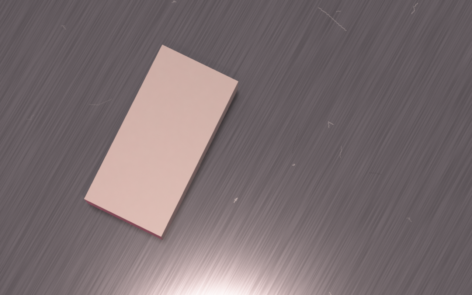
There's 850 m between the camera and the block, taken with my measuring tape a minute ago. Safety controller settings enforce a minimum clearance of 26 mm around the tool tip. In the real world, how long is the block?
103 mm
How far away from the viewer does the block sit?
About 850 mm, going by the photo. Is 850 m a typo?
